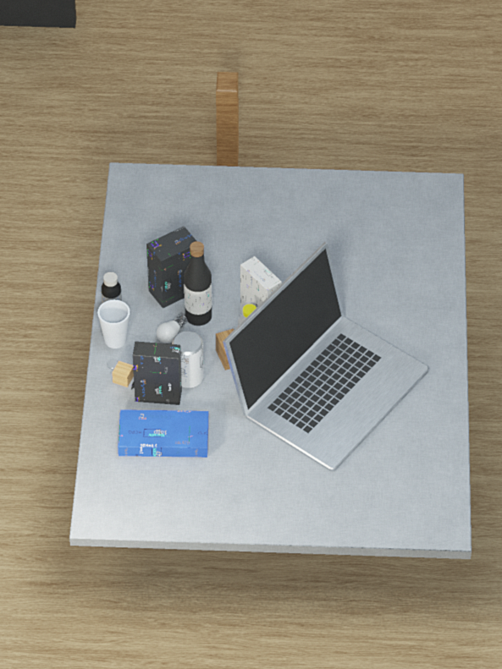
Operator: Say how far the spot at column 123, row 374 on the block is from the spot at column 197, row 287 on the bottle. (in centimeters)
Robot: Straight line: 25 centimetres.
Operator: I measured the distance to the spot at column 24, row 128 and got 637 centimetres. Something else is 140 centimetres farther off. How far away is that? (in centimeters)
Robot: Going by the figure you gave, it's 777 centimetres.
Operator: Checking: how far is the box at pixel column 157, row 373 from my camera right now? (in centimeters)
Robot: 485 centimetres.
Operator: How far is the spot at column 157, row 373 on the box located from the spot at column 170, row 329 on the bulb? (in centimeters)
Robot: Straight line: 17 centimetres.
